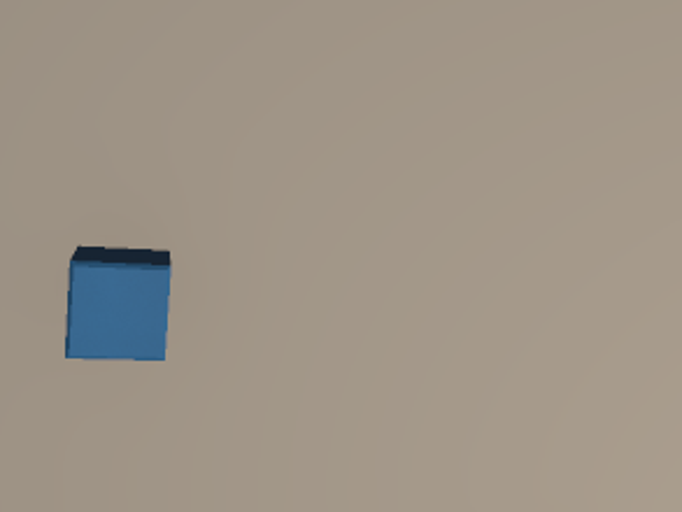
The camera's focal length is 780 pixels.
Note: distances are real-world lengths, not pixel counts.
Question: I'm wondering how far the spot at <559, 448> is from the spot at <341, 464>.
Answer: Around 8 cm.

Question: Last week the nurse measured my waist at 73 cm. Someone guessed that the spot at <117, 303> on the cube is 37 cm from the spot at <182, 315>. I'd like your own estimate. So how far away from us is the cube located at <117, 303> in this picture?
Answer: Around 21.3 cm.

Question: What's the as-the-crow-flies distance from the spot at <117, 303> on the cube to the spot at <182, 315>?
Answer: Around 3.5 cm.

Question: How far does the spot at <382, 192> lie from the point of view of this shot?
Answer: Around 25.4 cm.

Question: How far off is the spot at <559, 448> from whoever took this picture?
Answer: Around 28.6 cm.

